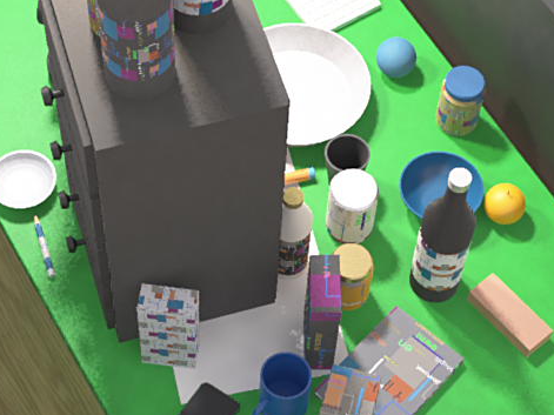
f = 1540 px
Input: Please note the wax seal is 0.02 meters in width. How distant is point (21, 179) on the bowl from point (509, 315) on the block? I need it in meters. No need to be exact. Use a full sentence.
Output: A straight line from point (509, 315) on the block to point (21, 179) on the bowl would be 0.8 meters long.
